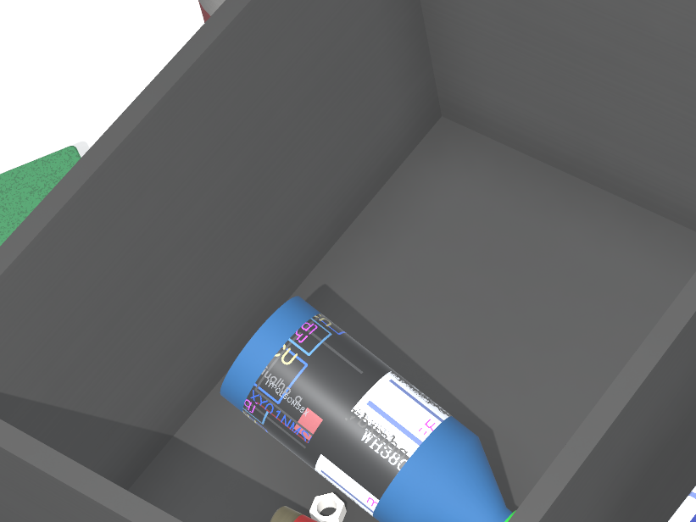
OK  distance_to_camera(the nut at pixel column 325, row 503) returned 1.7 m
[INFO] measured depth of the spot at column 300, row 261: 1.8 m
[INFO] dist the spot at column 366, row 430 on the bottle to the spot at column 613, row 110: 0.3 m
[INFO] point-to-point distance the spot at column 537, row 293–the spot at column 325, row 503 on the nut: 0.2 m
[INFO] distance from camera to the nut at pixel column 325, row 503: 1.7 m
